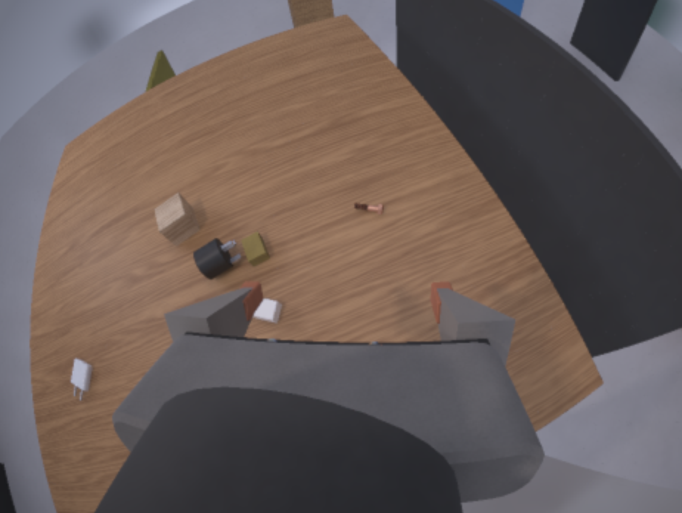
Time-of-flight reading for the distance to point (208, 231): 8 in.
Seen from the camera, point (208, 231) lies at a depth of 8 in.
